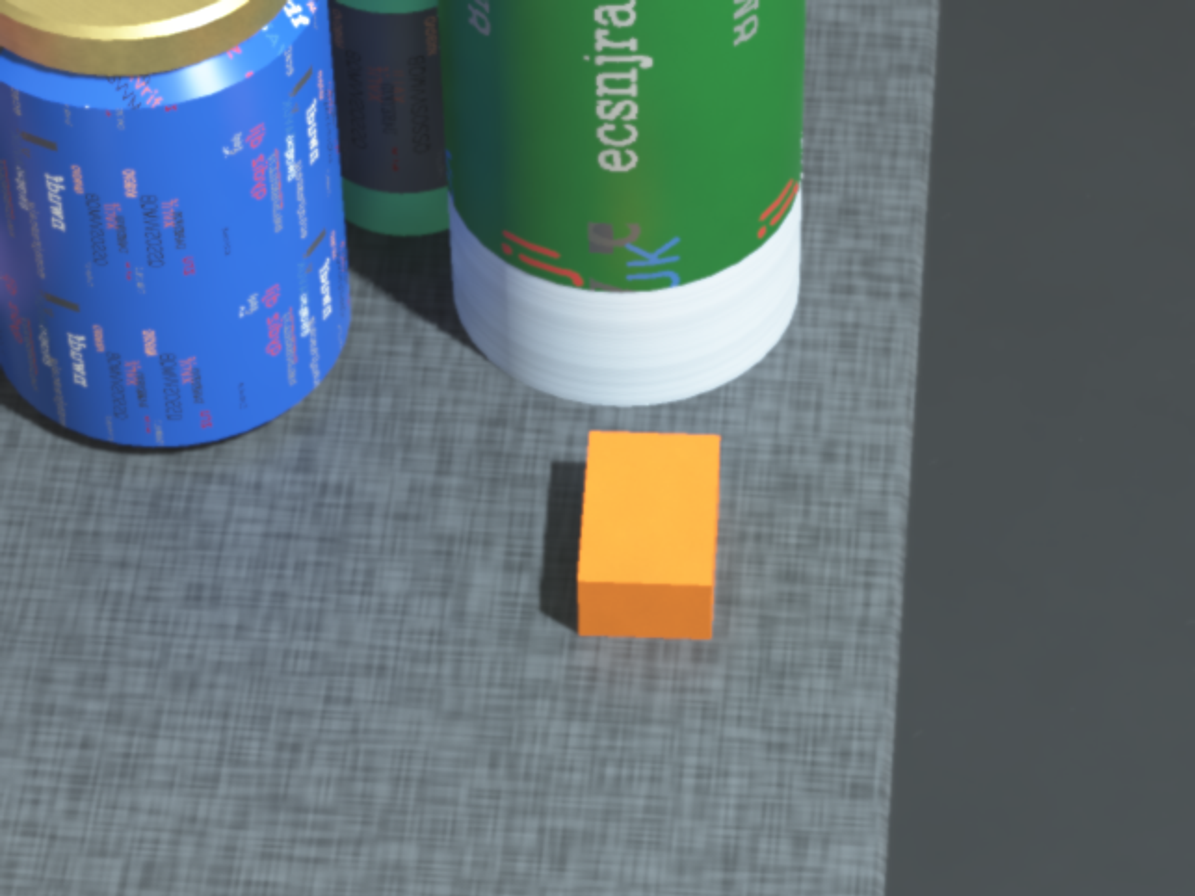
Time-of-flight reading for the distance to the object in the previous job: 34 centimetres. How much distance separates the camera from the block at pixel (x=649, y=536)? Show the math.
Physical size ≈ 3.2 cm
Endpoints: (582, 532), (716, 538)
Size in the image = √((716 − 582)² + (538 − 532)²) = 134 px
Focal length ≈ 4810 px
Distance = focal length × physical size / size in the image = 4810 × 3.2 / 134 = 114.9 cm
